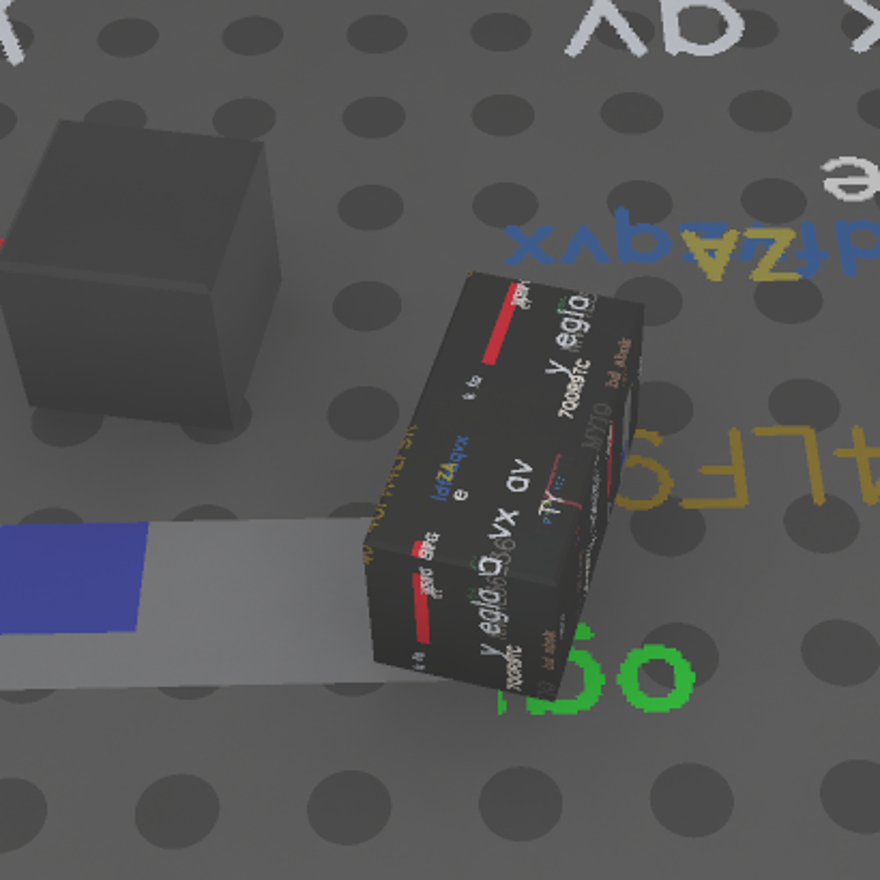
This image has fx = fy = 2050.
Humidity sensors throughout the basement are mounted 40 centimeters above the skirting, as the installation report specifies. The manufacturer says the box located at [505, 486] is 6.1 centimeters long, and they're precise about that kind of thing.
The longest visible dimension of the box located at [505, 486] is 6.1 centimeters.
